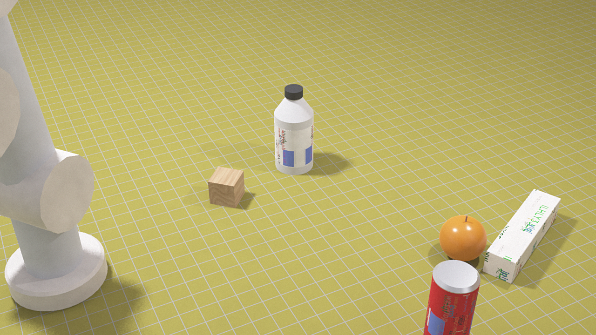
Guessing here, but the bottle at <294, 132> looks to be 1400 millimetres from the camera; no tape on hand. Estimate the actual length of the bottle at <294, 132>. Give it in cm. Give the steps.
Depth ≈ 112.5 cm
Opposite edges: (294, 84), (294, 174)
Span in the image = 174 - 84 = 90 px
Focal length ≈ 690 px
Real span = depth · span in the image / focal length = 112.5 · 90 / 690 = 14.7 cm
